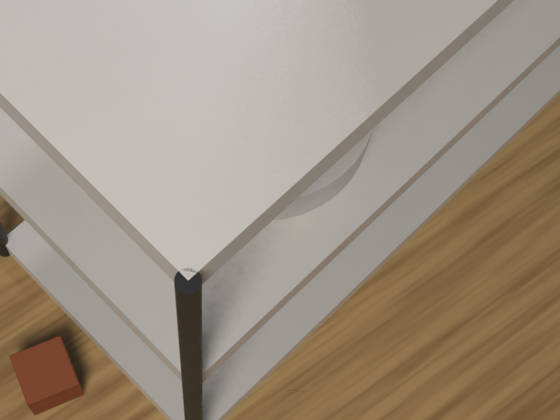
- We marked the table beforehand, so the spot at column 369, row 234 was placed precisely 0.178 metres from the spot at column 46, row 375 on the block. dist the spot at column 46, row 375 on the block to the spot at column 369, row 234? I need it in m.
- 0.178 meters.
